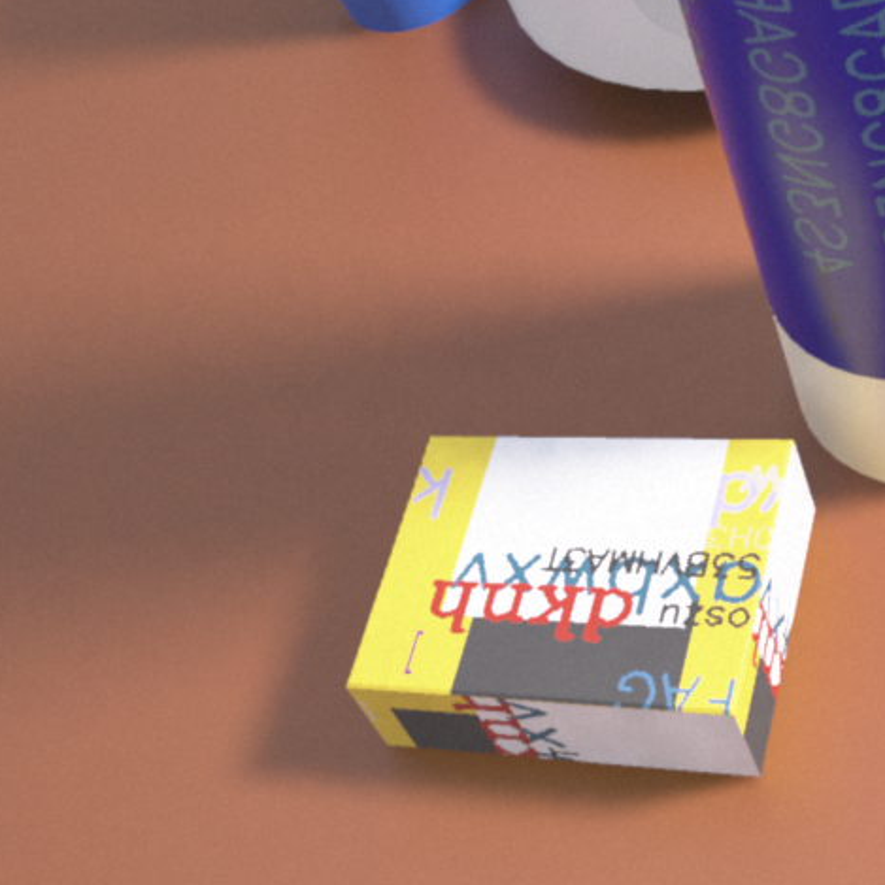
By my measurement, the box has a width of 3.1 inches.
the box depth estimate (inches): 13.7
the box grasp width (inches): 3.1
